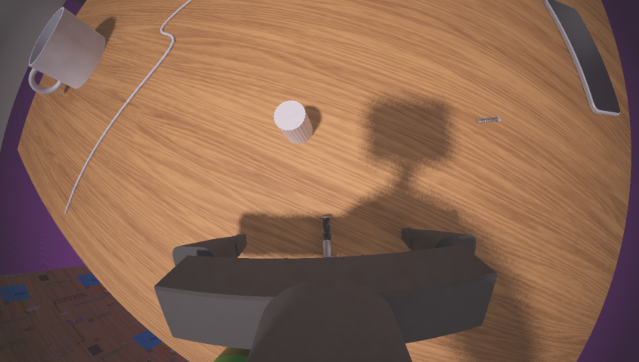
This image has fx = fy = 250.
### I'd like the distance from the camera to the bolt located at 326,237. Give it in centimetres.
16

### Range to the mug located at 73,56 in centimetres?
18.5

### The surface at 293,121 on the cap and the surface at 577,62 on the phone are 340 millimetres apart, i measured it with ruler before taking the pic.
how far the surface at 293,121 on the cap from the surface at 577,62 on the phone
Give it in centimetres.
34

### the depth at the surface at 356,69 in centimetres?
19.5

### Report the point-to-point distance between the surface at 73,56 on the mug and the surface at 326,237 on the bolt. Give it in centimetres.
41

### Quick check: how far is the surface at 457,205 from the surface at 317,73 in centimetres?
15.5

